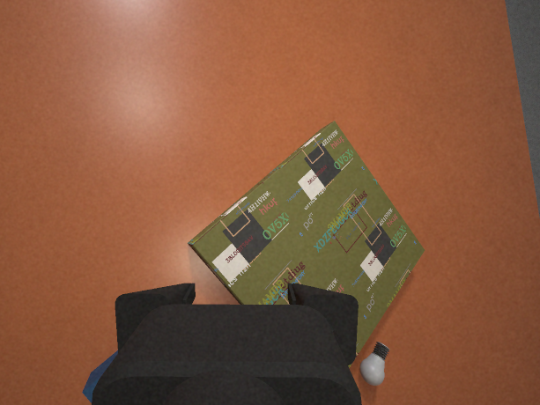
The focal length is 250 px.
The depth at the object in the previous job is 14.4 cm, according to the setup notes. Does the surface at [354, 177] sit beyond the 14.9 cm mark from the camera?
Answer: Yes.
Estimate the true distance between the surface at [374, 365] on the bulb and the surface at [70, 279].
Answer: 25 cm.
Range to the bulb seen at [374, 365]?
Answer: 23 cm.
